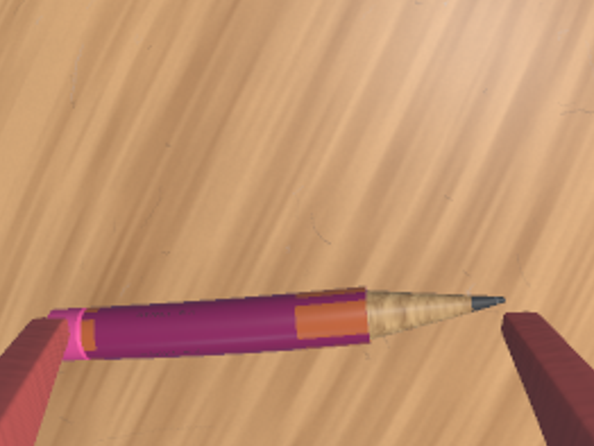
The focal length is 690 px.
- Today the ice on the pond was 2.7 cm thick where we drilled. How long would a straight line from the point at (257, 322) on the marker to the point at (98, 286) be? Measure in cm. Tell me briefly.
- Looks like 3.9 cm.
